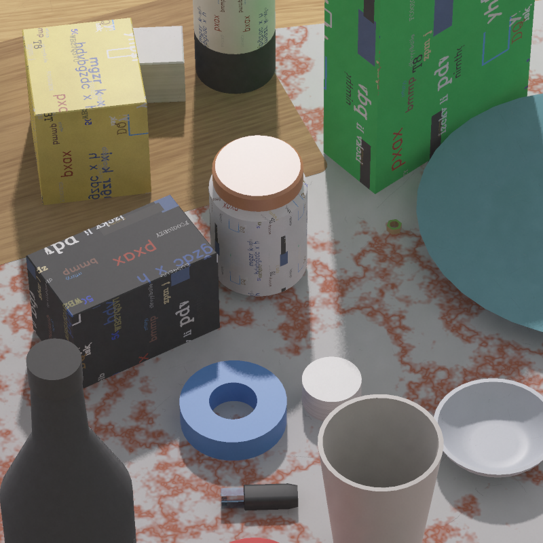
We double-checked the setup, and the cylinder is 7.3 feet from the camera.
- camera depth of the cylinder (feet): 7.3
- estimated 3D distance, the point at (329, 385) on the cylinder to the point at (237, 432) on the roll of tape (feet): 0.3
